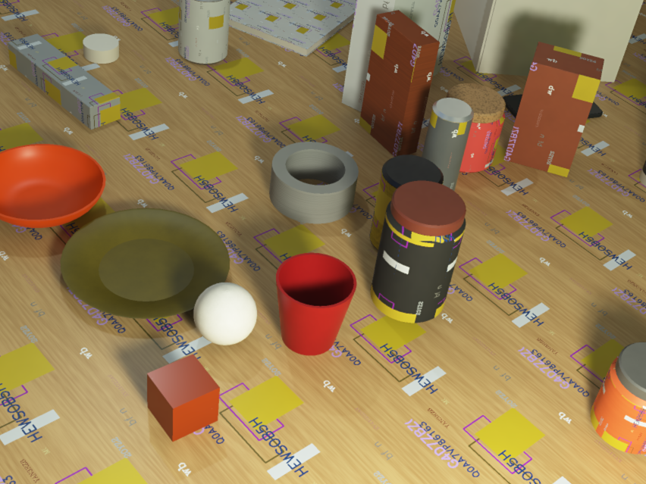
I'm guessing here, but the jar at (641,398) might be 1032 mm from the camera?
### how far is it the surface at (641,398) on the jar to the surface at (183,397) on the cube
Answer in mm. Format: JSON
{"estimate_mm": 446}

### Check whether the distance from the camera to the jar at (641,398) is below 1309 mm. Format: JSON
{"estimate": true}

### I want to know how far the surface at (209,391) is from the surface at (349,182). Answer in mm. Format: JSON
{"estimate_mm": 382}

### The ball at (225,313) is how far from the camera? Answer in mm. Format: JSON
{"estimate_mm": 997}

